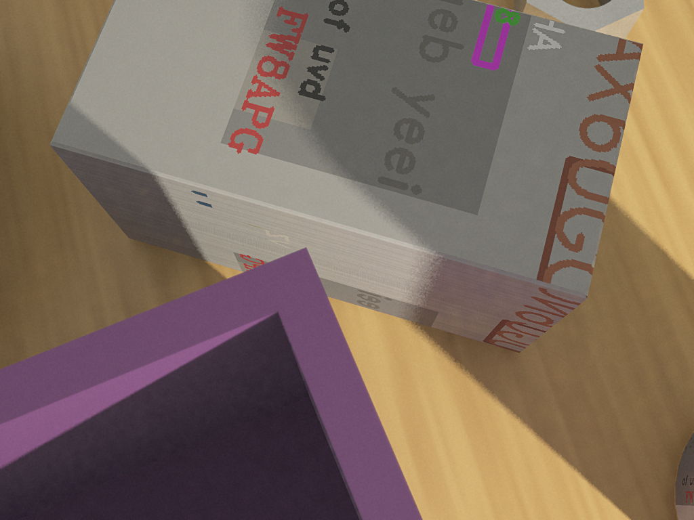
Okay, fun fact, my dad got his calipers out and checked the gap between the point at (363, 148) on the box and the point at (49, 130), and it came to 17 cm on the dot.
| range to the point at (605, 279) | 32 cm |
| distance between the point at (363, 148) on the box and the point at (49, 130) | 17 cm |
